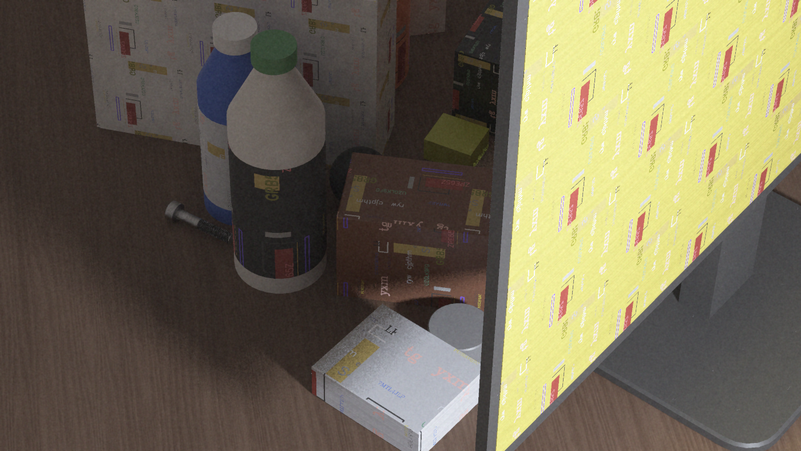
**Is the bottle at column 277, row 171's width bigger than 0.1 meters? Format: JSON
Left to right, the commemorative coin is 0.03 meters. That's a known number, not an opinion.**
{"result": false}

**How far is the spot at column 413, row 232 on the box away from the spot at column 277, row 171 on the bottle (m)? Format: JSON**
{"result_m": 0.1}

